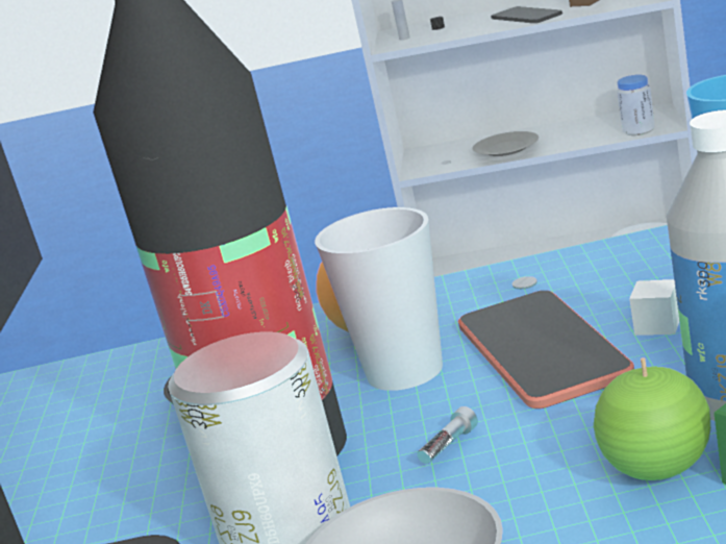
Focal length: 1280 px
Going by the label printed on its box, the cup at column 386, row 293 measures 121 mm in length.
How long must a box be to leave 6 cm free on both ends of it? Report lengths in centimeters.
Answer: That would be 24.1 cm.
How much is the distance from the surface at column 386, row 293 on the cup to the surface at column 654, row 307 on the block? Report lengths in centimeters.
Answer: 17.7 cm
